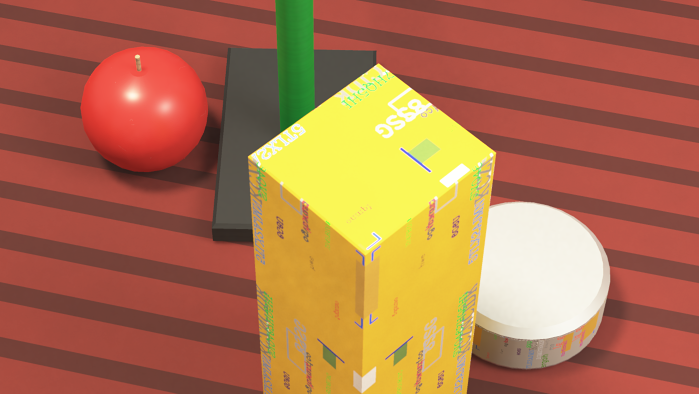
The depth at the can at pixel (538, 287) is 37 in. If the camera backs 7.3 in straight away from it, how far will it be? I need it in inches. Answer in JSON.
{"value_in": 44.3}
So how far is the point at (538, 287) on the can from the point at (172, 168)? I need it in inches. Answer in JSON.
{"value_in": 10.1}
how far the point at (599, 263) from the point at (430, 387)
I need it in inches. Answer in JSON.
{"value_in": 5.5}
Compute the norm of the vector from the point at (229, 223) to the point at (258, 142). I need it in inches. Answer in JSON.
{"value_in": 2.6}
